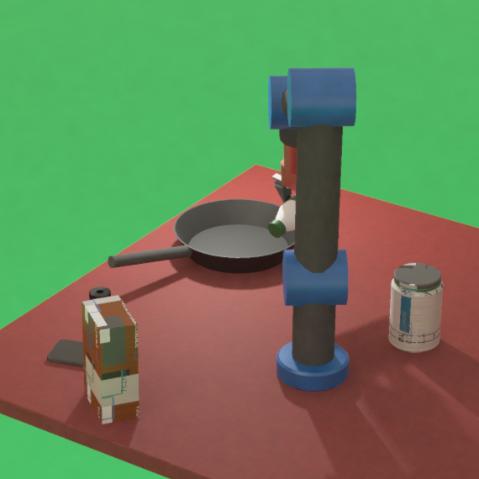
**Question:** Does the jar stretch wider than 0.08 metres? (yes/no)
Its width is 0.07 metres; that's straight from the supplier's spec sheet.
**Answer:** no

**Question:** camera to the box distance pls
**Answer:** 2.54 metres

